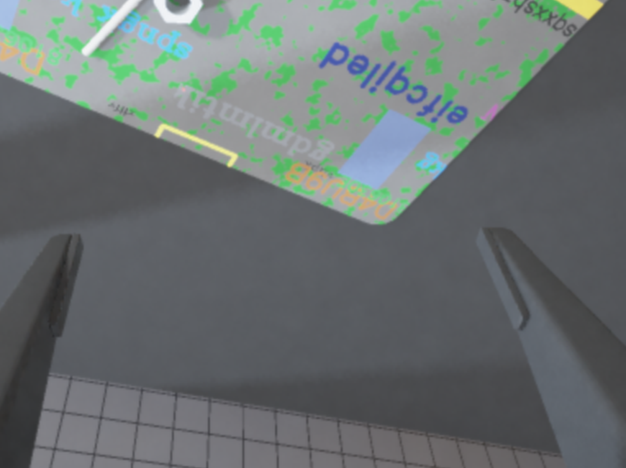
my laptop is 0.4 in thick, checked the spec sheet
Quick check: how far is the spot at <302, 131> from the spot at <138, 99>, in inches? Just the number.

3.6

